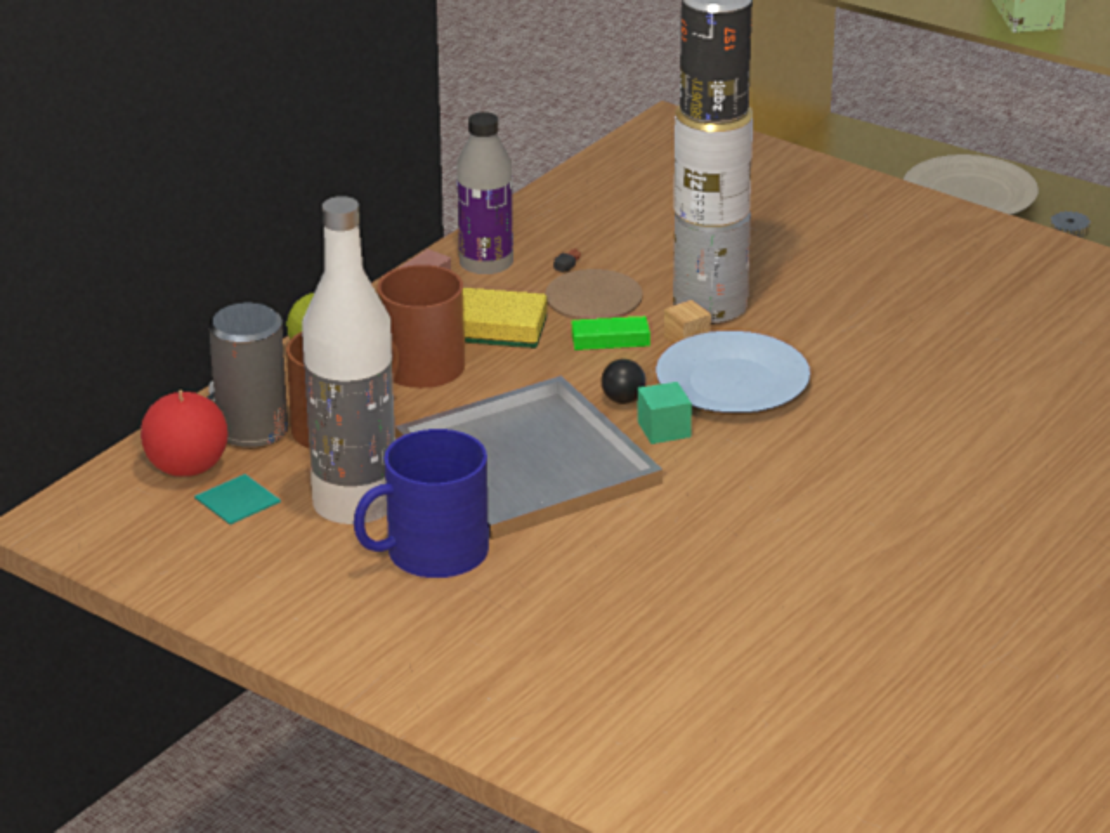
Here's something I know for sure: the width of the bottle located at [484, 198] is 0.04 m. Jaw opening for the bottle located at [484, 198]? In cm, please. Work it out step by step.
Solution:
Real size = 4.0 cm, as given
There's nothing to calculate: the width is 4.0 cm.
